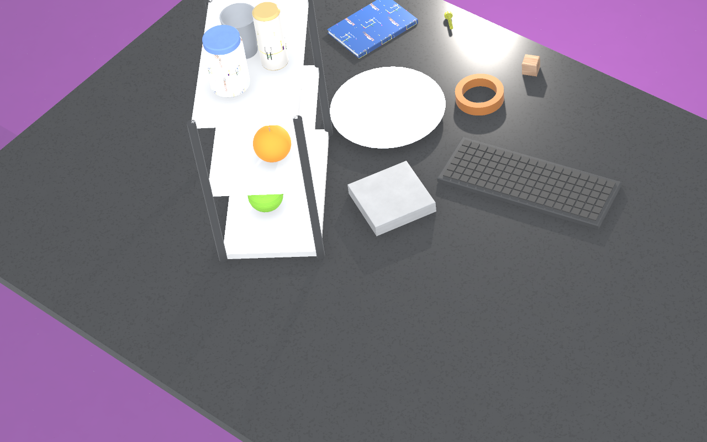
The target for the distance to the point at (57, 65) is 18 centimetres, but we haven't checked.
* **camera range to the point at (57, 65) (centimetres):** 486
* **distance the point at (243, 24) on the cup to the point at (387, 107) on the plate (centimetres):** 53
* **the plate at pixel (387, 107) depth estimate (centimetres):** 372
